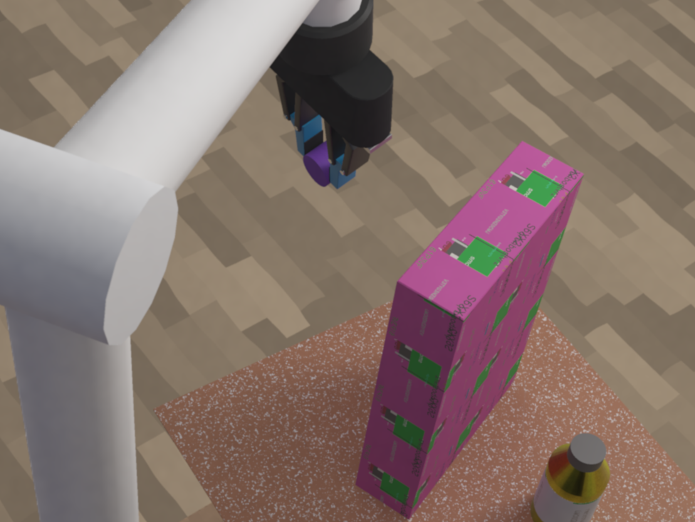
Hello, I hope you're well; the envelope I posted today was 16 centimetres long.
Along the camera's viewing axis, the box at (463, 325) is 97 centimetres out.
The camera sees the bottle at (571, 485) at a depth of 113 centimetres.
